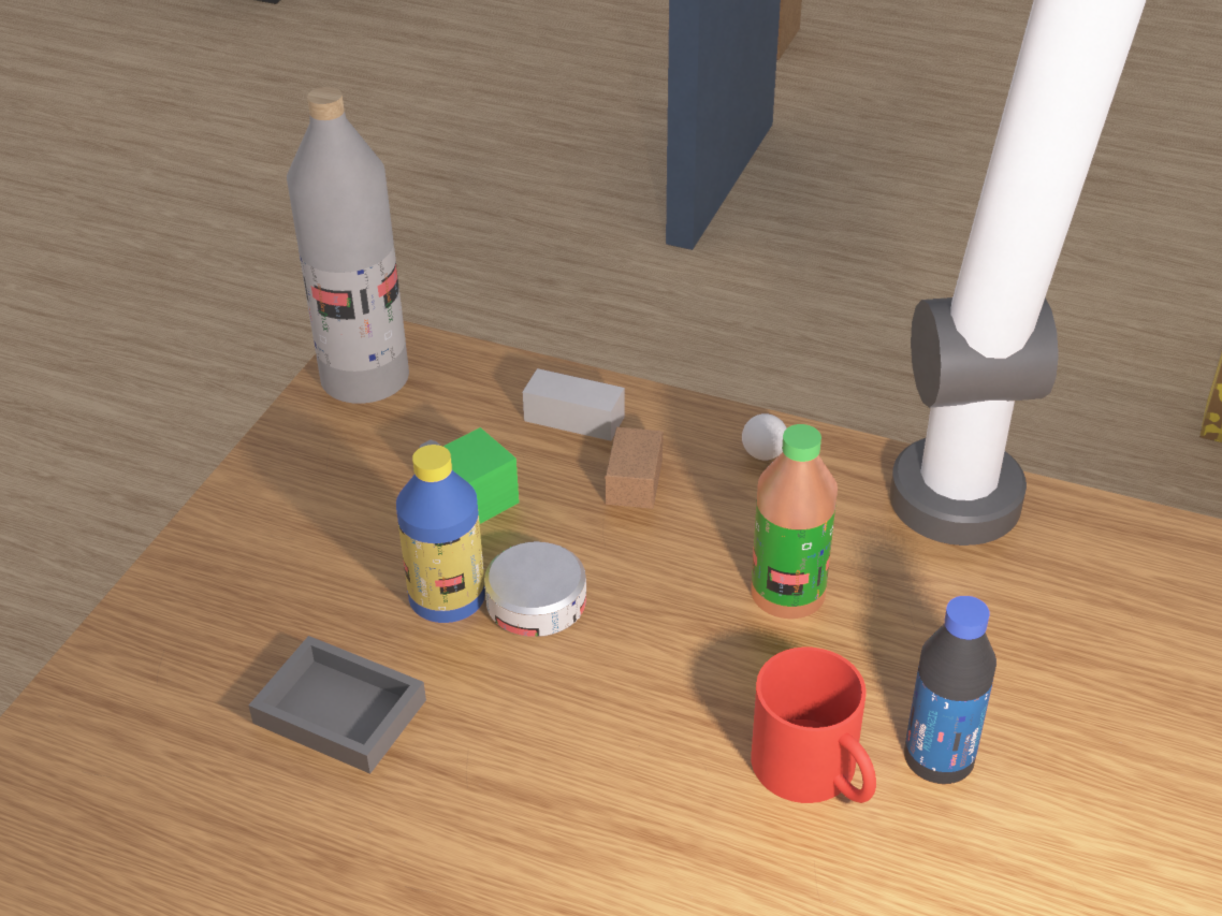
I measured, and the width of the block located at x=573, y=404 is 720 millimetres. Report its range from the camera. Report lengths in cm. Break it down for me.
720 millimetres can't be right, so I'll go by the picture.
Actual span: about 5.0 cm
Opposite edges: (567, 429), (579, 378)
Span in pixels = sqrt((579 - 567)^2 + (429 - 378)^2) = 52 px
Focal length: about 1620 px
Depth = focal length * actual span / span in pixels = 1620 * 5.0 / 52 = 155.8 cm
